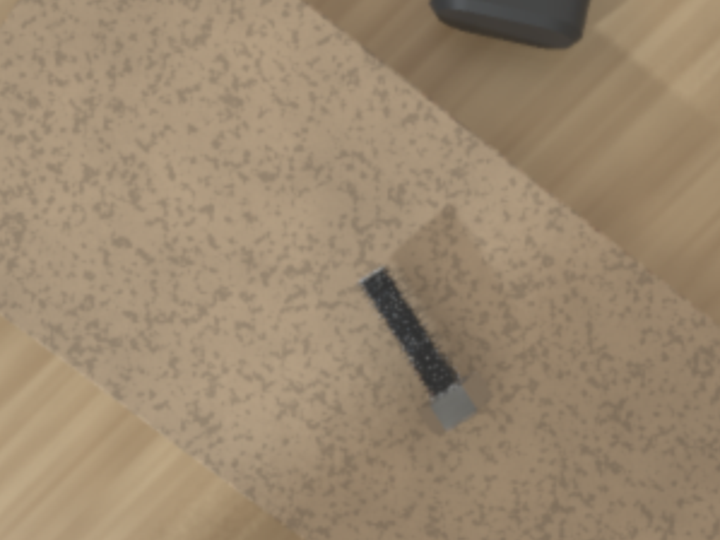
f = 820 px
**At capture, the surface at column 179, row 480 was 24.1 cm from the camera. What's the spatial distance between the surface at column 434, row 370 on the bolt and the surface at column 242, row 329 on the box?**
5.2 cm

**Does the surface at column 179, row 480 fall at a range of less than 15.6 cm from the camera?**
no

